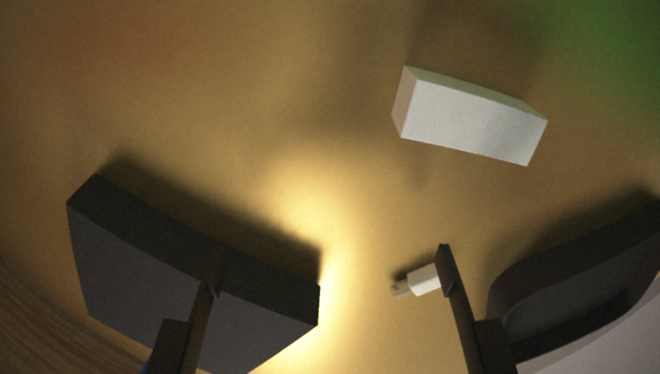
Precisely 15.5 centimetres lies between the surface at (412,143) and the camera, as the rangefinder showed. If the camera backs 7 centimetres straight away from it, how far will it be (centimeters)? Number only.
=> 22.5
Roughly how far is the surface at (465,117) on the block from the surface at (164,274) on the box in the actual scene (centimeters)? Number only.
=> 20
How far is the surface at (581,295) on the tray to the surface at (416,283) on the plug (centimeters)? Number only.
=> 24.9
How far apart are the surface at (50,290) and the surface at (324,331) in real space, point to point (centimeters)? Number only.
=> 46.1
